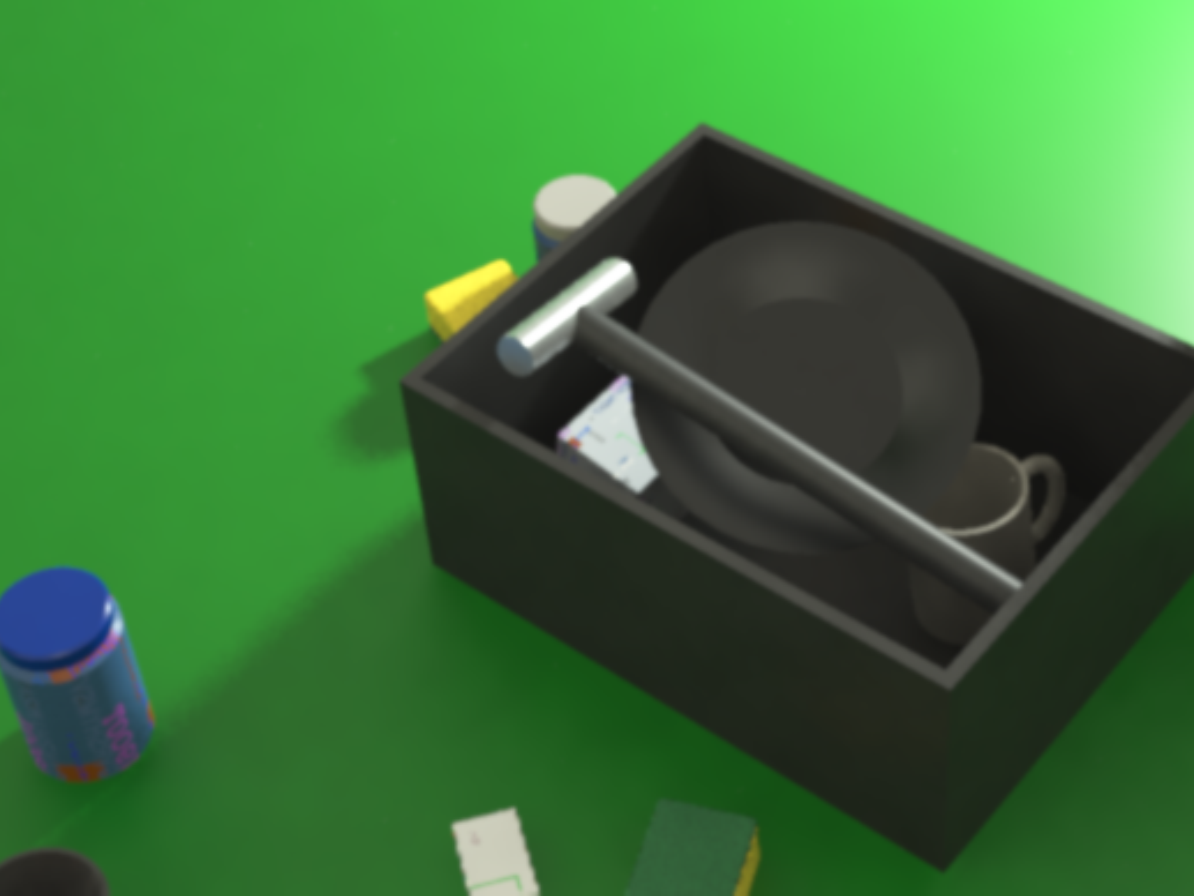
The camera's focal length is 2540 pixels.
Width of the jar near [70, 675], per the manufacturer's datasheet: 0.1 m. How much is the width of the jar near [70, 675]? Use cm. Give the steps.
Physical size = 10.0 cm (given)
There's nothing to calculate: the width is 10.0 cm.
